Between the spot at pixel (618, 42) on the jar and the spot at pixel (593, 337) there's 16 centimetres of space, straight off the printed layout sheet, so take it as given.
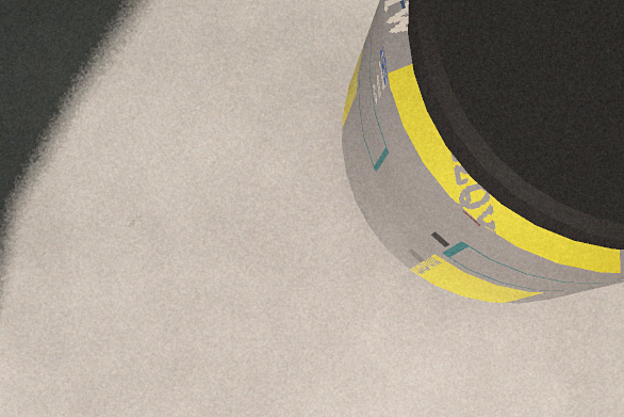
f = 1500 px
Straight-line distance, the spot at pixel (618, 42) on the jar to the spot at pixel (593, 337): 16 centimetres.
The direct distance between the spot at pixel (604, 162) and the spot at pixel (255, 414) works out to 16.7 centimetres.
